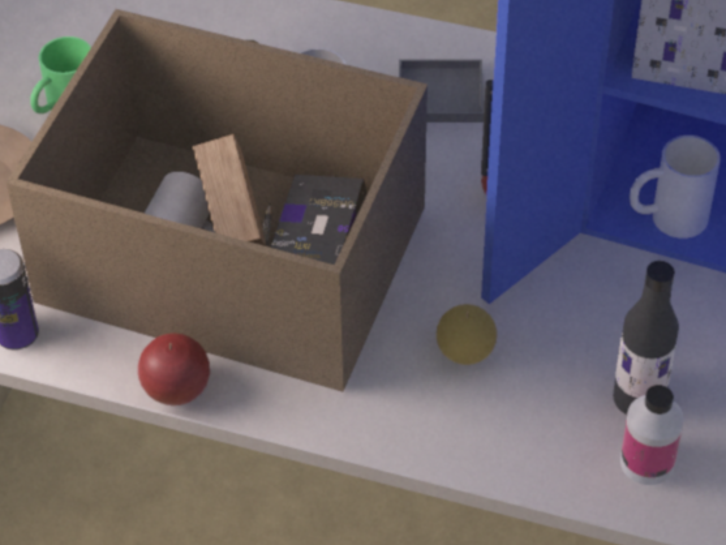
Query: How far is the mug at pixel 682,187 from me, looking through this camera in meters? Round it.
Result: 2.3 m
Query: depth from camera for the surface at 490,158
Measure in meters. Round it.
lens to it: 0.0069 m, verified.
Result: 0.0069 m can't be right. It looks like about 2.1 m.
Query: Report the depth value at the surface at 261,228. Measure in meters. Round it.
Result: 2.3 m
